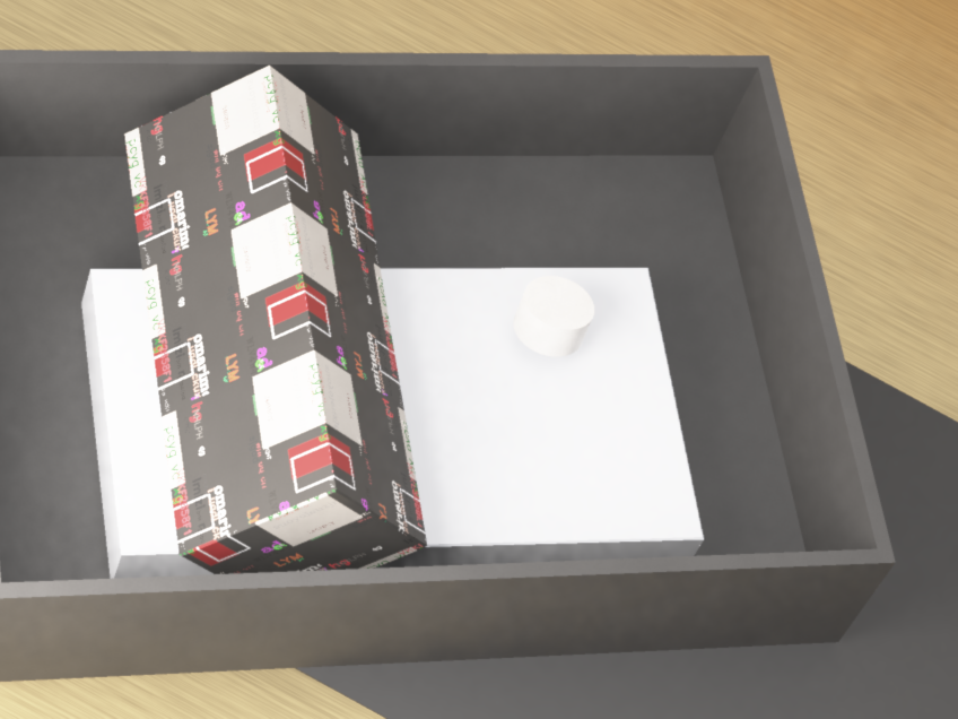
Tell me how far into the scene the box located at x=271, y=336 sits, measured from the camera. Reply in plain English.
Roughly 4.6 ft from the viewpoint.
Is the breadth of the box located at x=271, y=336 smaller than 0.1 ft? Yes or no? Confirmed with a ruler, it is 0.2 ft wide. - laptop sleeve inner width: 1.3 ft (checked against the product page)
No.
